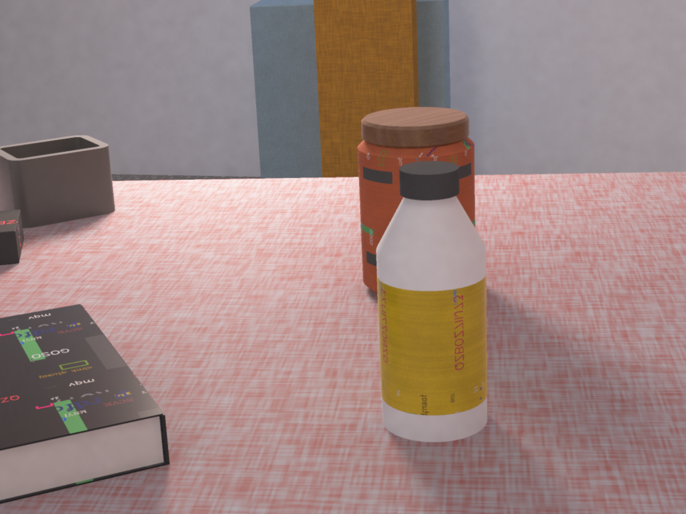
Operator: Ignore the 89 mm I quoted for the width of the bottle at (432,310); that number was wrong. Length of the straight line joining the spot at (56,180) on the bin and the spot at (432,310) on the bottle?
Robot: Roughly 551 mm.
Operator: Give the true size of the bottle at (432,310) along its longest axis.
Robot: Roughly 143 mm.
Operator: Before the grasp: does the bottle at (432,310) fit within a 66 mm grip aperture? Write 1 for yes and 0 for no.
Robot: 1
